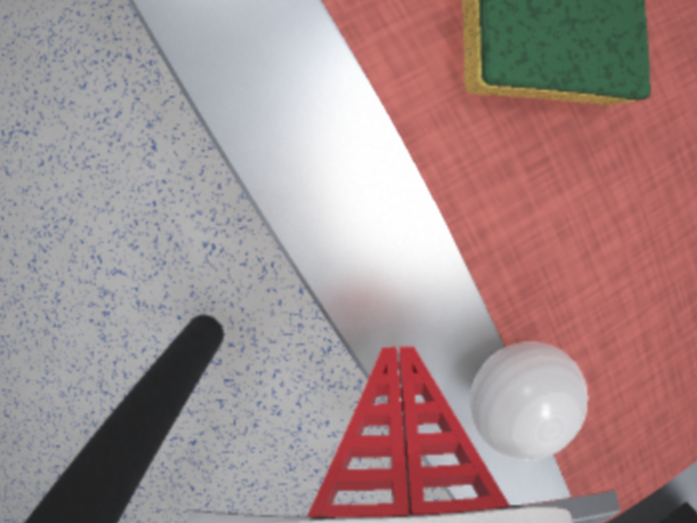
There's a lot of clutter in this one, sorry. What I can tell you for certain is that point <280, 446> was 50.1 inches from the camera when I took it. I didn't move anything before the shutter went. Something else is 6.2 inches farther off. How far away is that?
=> 56.3 inches.
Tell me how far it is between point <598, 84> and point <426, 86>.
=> Around 2.4 inches.
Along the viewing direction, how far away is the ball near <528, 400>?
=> Around 5.7 inches.
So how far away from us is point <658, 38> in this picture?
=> Around 6.3 inches.
